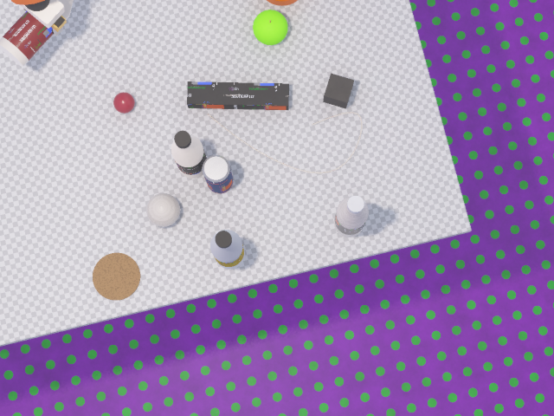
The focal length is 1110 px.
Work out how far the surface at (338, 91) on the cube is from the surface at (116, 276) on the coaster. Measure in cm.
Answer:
Roughly 57 centimetres.
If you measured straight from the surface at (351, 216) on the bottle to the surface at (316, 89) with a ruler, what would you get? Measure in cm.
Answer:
Somewhere around 35 centimetres.
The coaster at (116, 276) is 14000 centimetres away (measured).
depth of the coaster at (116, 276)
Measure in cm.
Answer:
About 221 centimetres, going by the photo. Is 14000 centimetres a typo?
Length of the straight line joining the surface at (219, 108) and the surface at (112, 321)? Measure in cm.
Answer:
~107 centimetres
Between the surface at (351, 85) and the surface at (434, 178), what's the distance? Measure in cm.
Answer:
That's roughly 25 centimetres.
